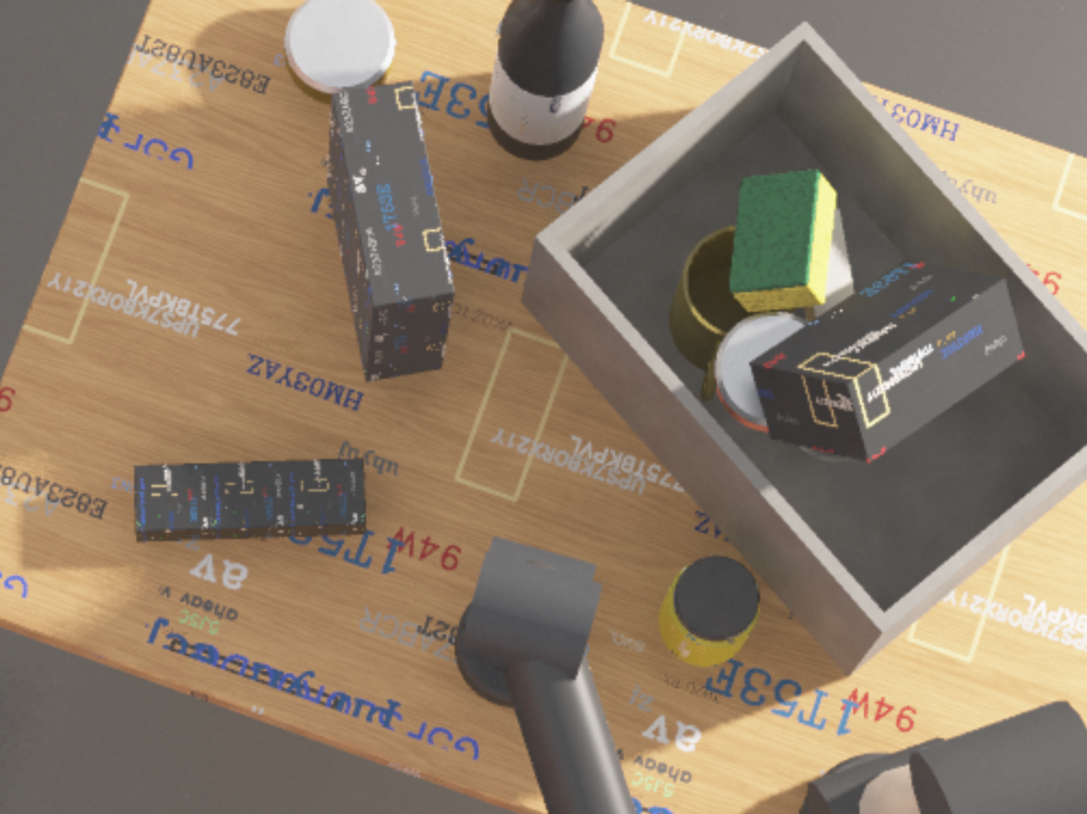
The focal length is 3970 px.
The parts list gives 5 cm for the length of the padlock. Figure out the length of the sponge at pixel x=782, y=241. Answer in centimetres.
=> Around 10 cm.
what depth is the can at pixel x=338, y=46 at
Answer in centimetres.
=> Around 305 cm.
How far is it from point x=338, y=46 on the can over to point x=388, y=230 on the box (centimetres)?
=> Around 27 cm.
